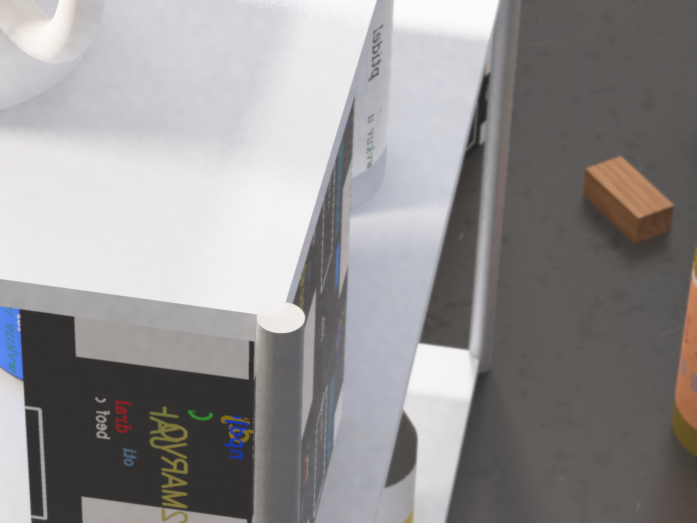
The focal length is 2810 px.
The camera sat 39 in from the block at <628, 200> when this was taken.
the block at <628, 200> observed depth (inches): 39
